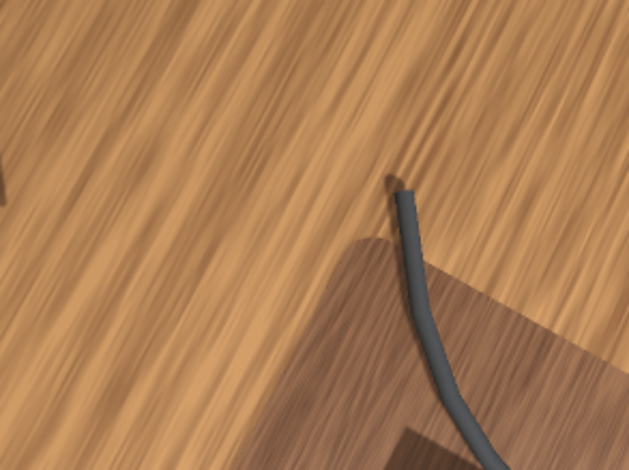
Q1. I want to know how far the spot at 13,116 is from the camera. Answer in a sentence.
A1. The scene depth at the spot at 13,116 is 254 mm.

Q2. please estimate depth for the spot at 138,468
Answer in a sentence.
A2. Seen from the camera, the spot at 138,468 lies at a depth of 239 mm.

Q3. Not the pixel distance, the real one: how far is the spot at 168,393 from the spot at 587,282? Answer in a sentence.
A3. A straight line from the spot at 168,393 to the spot at 587,282 would be 143 mm long.

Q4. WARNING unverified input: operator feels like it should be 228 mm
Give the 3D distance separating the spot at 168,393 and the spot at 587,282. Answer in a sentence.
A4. The vector from the spot at 168,393 to the spot at 587,282 has a length of 143 mm.

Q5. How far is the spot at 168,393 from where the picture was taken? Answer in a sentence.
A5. Measured from the camera, the spot at 168,393 is 245 mm away.

